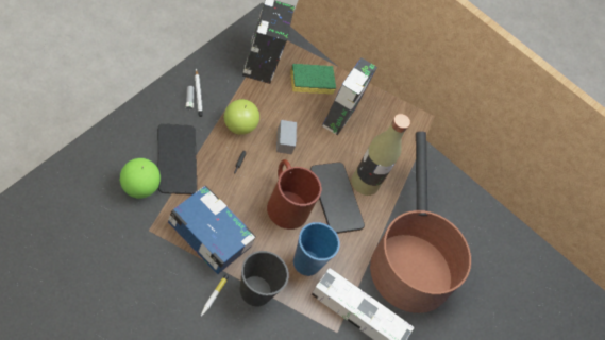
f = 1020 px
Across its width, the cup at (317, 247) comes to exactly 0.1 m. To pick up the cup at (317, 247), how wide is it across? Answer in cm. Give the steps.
Physical size = 10.0 cm, as given
Answer: 10.0 cm
